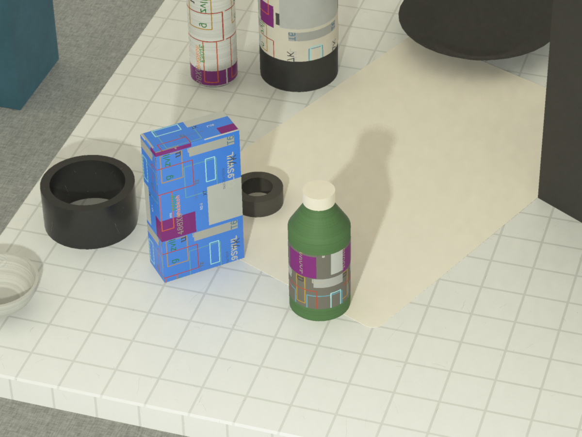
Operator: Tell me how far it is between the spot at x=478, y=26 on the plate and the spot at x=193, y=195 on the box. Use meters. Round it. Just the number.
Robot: 0.5
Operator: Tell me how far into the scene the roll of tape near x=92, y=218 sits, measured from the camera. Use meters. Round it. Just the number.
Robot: 1.9
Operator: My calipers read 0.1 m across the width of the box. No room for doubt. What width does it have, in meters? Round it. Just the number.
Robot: 0.1
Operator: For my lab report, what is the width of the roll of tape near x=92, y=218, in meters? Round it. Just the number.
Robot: 0.1
